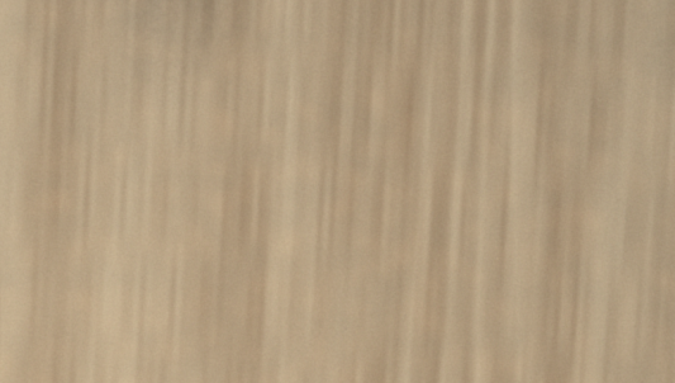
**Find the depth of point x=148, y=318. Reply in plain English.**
The distance between the lens and point x=148, y=318 is 0.212 meters.

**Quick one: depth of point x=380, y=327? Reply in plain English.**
Seen from the camera, point x=380, y=327 lies at a depth of 0.217 meters.

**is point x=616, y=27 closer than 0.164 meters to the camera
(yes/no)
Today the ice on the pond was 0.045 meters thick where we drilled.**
No.

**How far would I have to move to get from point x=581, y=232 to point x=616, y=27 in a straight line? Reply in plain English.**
The distance from point x=581, y=232 to point x=616, y=27 is 0.05 meters.

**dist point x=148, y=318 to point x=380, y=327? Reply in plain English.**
As the crow flies, point x=148, y=318 to point x=380, y=327 is 0.056 meters.

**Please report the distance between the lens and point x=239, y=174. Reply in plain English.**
The camera is separated from point x=239, y=174 by 0.213 meters.

